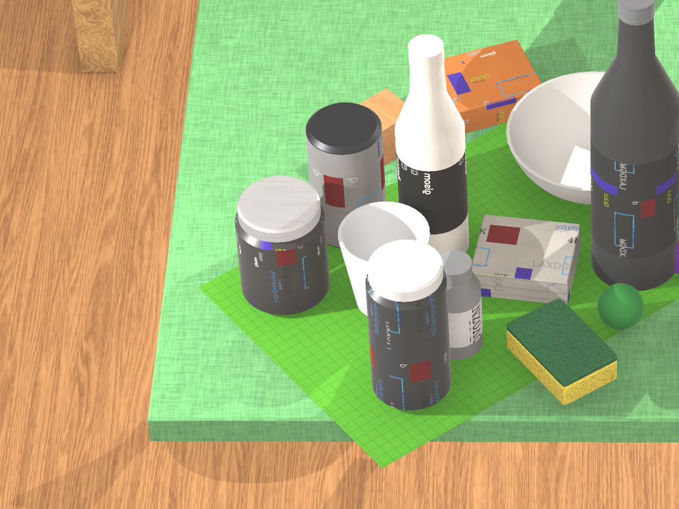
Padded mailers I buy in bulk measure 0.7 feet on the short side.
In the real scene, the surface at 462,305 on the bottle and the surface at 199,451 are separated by 3.2 feet, point to point.
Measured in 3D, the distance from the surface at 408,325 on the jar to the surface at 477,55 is 1.4 feet.
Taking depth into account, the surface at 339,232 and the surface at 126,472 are 3 feet apart.
